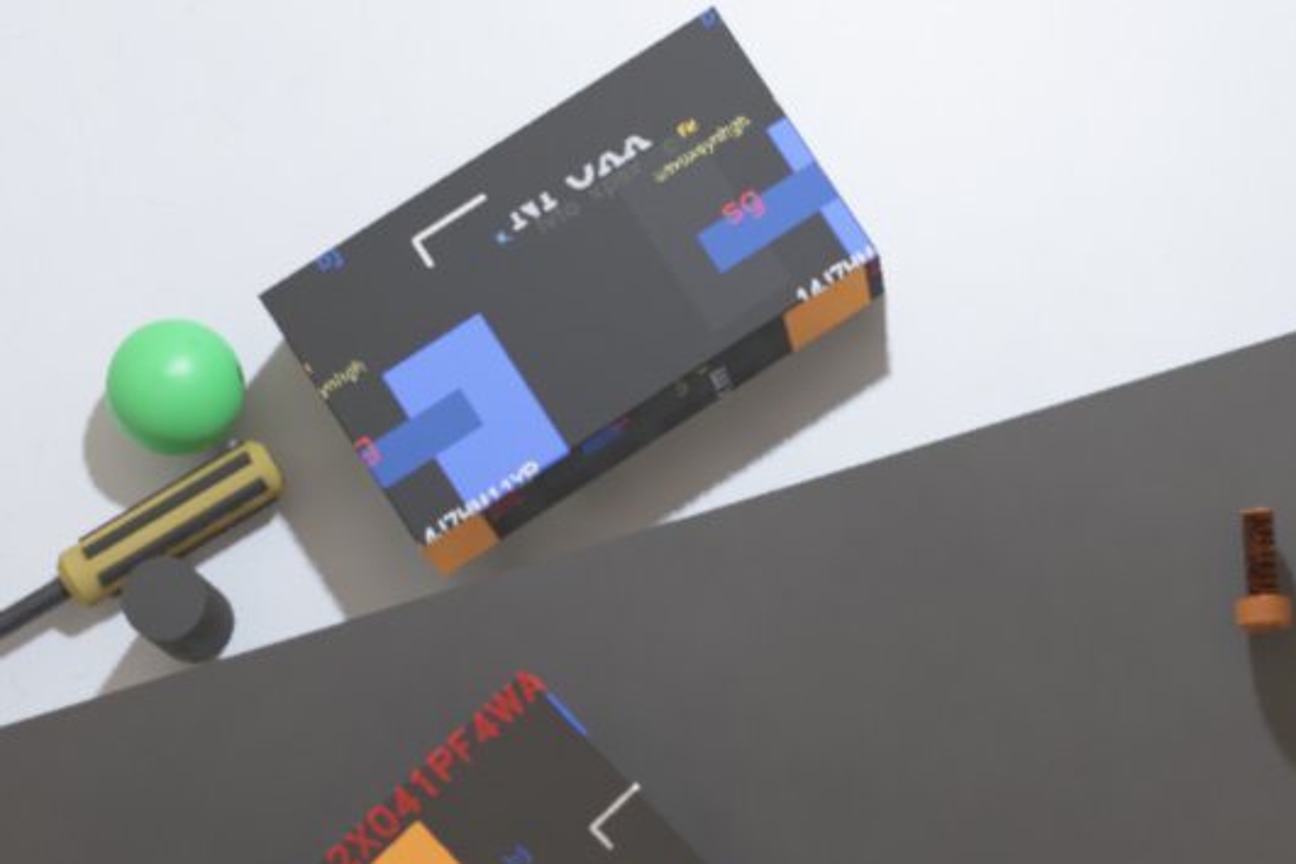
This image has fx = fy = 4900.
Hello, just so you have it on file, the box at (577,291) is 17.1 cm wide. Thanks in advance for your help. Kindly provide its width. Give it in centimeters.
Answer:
17.1
